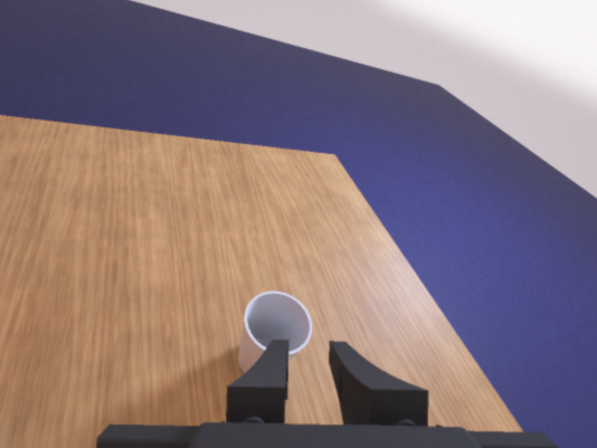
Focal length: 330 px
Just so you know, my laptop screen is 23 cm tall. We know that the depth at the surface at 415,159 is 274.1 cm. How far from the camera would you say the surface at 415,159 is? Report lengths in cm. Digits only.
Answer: 274.1
